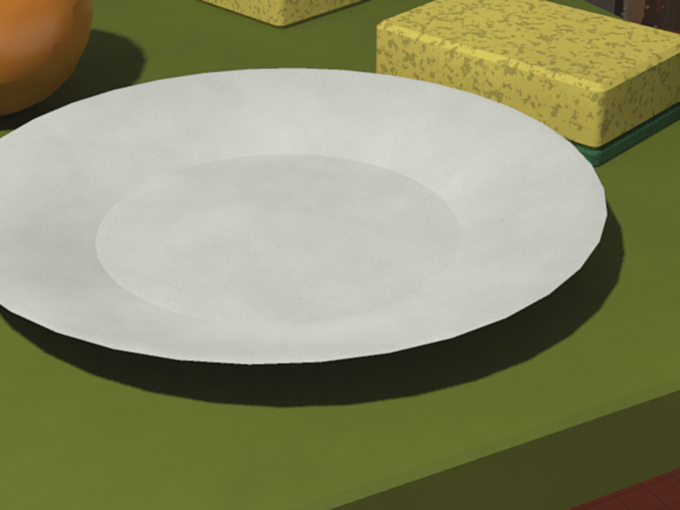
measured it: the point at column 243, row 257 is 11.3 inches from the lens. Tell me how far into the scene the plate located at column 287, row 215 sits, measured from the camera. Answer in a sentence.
It's 12 inches away.
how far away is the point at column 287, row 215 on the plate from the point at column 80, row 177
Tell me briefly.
1.9 inches
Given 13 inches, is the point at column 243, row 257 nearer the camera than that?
Yes
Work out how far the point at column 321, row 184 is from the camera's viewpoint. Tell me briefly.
12.5 inches.
